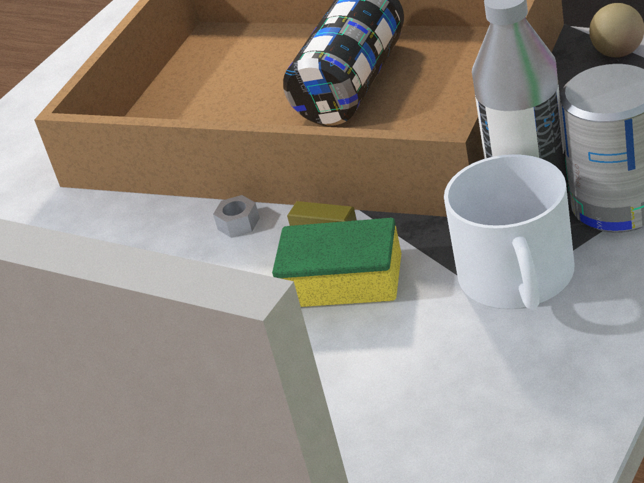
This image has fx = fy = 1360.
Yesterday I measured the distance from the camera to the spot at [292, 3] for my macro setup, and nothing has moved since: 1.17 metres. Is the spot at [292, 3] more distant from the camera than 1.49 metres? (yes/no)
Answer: no
